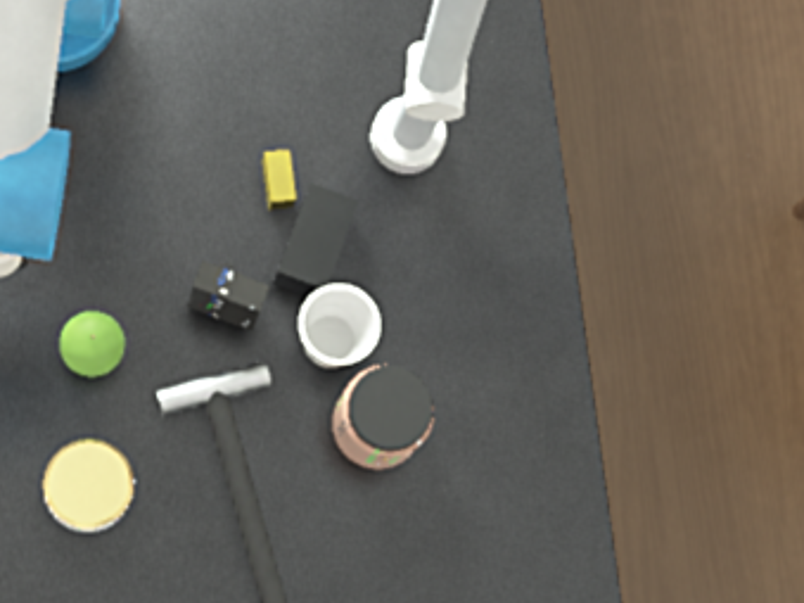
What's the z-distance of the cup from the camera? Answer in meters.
roughly 2.17 meters

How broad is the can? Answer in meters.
roughly 0.08 meters

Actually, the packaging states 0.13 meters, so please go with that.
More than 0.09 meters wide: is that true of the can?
yes

